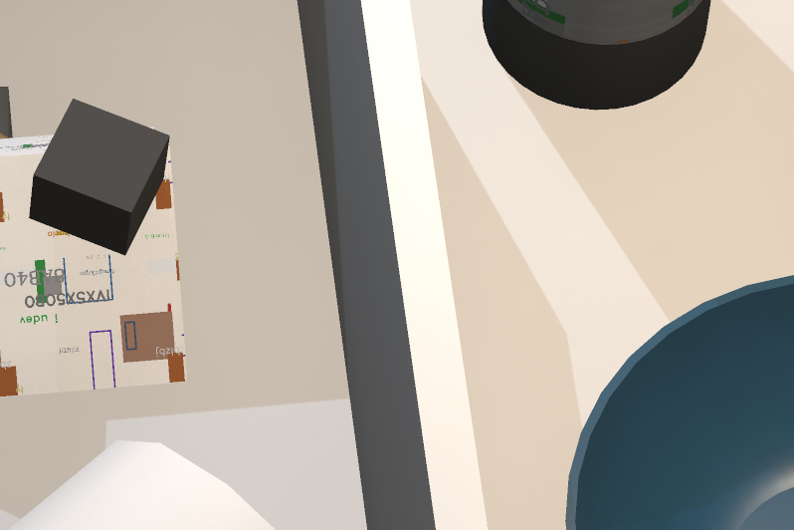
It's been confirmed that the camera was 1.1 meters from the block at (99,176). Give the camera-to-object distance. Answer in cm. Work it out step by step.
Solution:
Depth ~ 110.0 cm, as given
No estimate is needed, so the answer is 110.0 cm.
